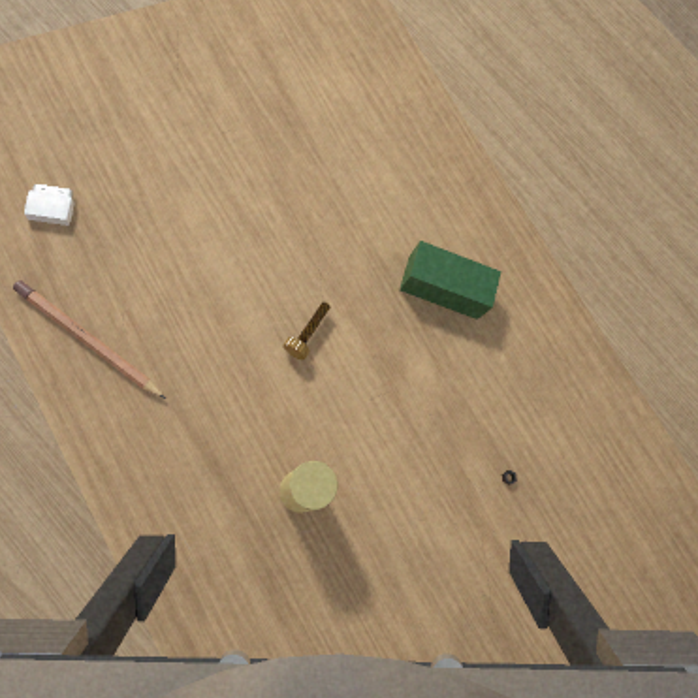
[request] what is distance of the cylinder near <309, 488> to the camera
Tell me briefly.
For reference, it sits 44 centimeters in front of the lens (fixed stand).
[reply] No need to estimate: it's 44 centimeters.
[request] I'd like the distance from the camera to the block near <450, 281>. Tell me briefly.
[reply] It's 57.1 centimeters away.
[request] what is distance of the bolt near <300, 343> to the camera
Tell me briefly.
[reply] The depth is 53 centimeters.
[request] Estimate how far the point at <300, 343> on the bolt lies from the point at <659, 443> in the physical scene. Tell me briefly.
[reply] I get 39.4 centimeters.
